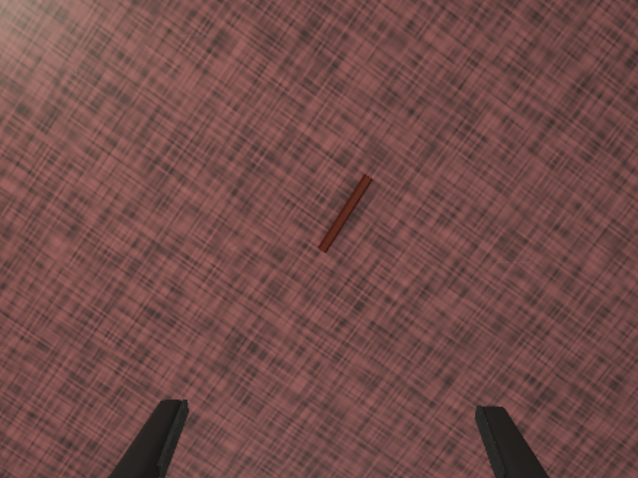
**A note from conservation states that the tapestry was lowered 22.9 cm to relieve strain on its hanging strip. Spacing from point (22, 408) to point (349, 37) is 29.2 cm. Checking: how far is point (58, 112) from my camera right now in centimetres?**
around 30.1 centimeters

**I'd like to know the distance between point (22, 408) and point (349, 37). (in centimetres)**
29.2 centimeters

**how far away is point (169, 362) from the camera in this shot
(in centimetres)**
around 31.7 centimeters

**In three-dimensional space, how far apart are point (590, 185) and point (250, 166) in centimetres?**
around 19.6 centimeters

